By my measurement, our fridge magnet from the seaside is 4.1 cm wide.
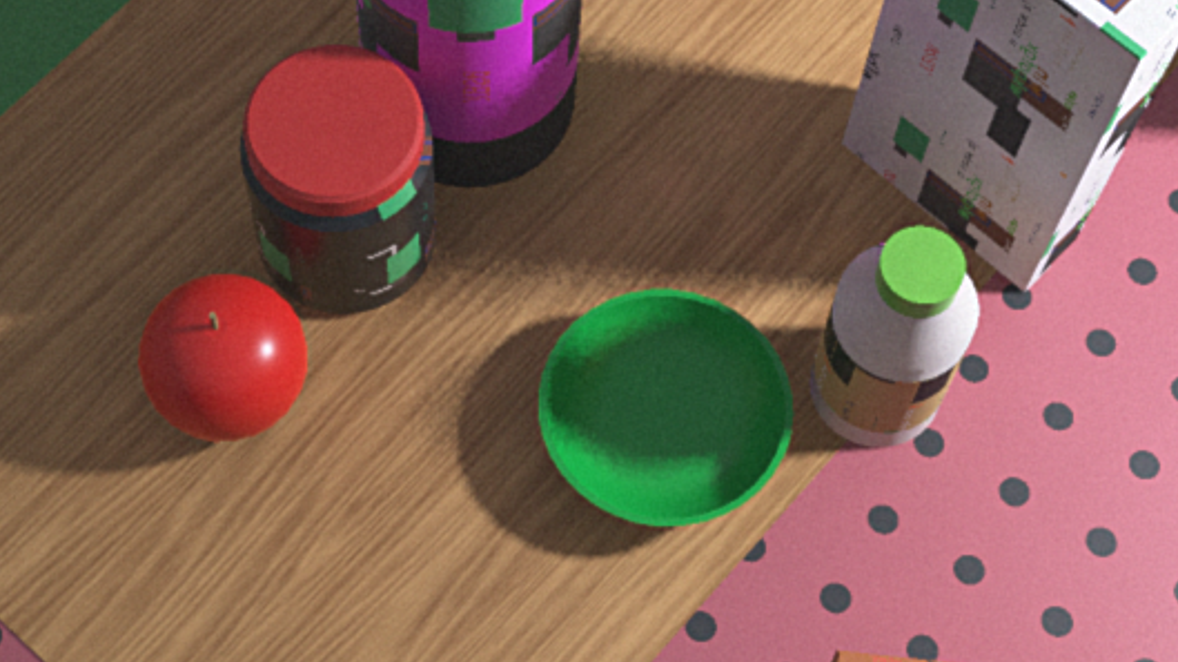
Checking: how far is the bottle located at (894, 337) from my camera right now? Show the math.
True size ≈ 4.9 cm
Edge pixels: (829, 313), (960, 357)
Apparent size = √((960 - 829)² + (357 - 313)²) = 138 px
Focal length ≈ 2340 px
Depth = focal length × true size / apparent size = 2340 × 4.9 / 138 = 83.1 cm
